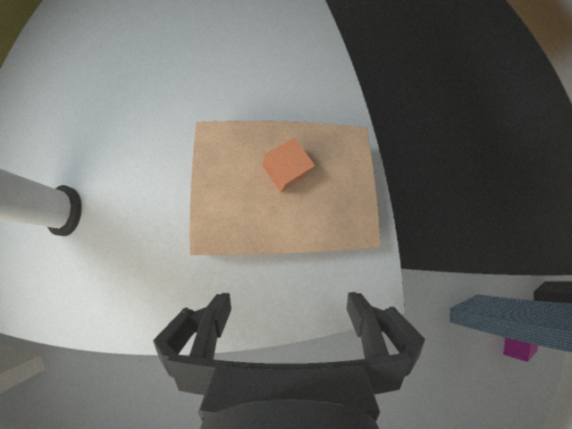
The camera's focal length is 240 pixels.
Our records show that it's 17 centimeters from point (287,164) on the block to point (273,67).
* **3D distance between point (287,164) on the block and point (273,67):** 17 centimeters
